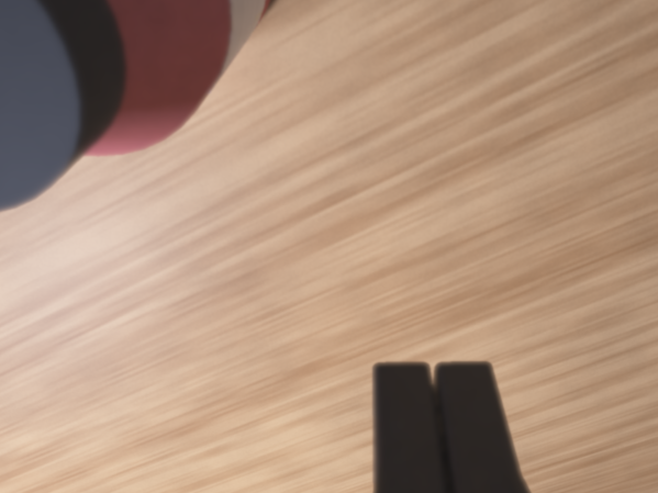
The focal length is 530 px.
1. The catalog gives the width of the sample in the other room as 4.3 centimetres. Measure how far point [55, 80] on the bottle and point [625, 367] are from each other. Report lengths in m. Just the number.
0.228
